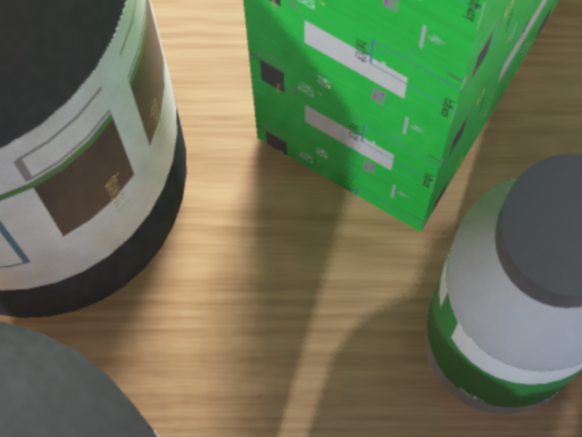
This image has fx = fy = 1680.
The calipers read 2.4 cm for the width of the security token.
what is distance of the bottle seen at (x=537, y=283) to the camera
roughly 34 cm
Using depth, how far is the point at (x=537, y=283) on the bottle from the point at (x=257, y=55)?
roughly 10.6 cm
